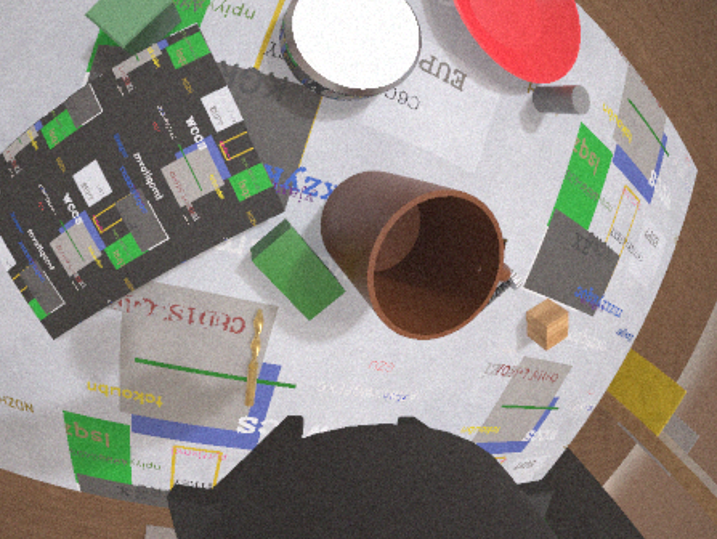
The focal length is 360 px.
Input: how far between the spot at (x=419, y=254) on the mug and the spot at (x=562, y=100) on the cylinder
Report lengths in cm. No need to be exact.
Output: 18 cm
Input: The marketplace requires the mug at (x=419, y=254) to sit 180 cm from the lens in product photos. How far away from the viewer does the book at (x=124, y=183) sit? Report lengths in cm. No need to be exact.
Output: 18 cm
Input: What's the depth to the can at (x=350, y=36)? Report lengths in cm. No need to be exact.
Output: 18 cm
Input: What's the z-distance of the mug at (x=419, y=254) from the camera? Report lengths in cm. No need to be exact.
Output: 26 cm
